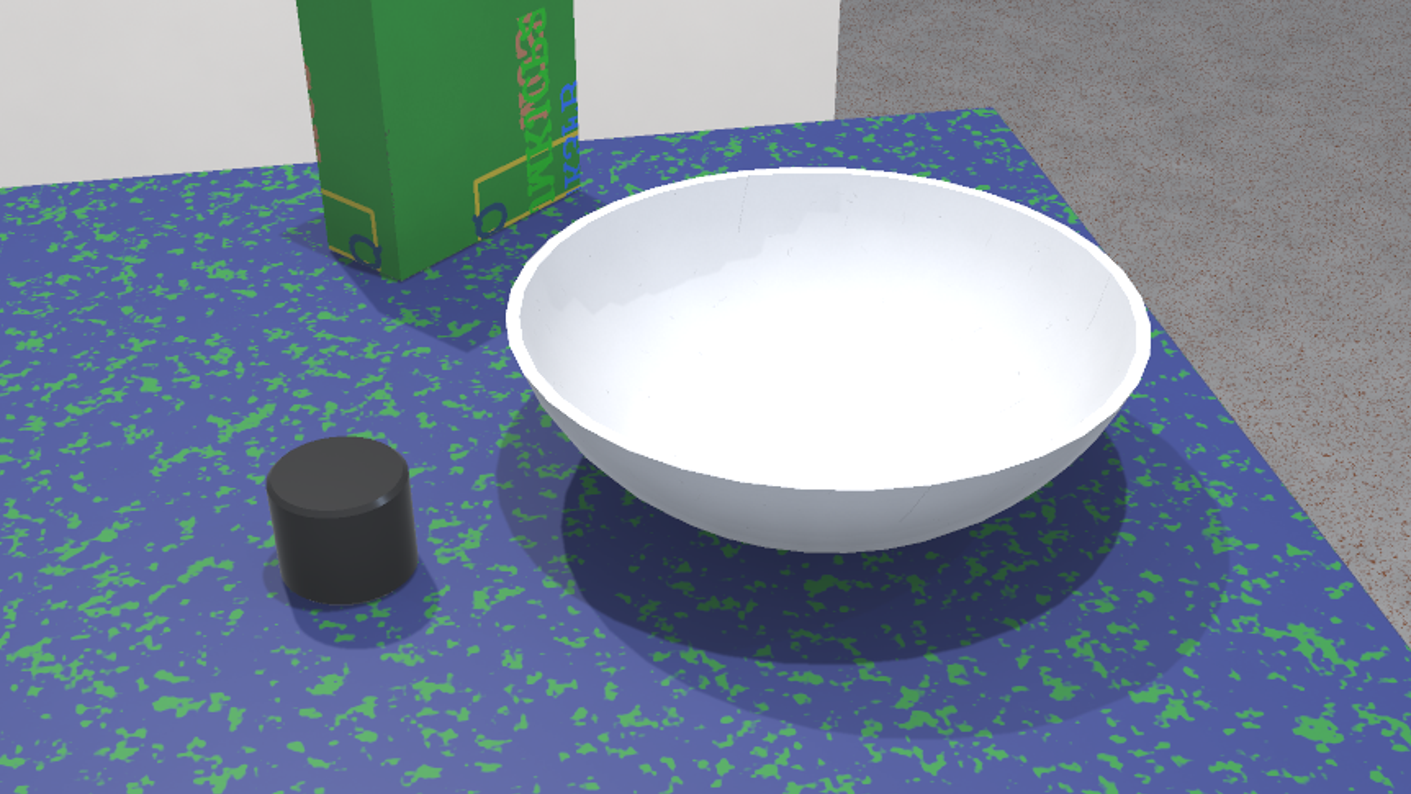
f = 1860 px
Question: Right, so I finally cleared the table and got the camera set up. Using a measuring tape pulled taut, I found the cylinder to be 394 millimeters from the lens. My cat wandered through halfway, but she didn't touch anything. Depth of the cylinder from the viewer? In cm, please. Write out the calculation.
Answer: Depth = 39.4 cm, as given
No estimate is needed, so the answer is 39.4 cm.
